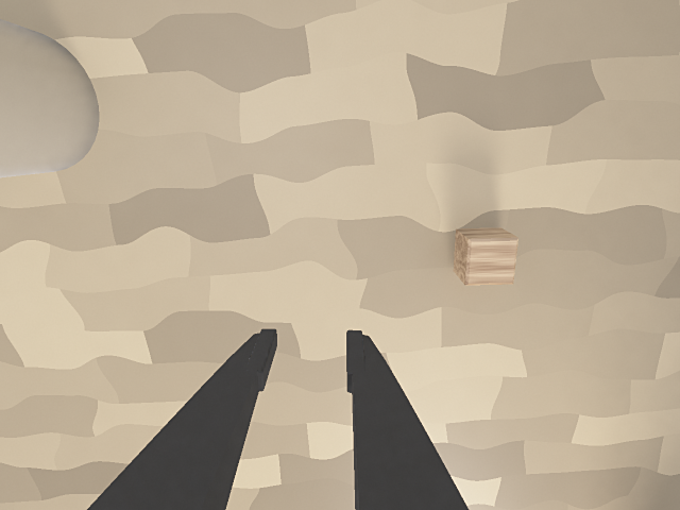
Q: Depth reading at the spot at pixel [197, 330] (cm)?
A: Approximately 22.7 cm.
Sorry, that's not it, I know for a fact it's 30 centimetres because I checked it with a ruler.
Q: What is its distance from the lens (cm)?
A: That's given as 30 cm.
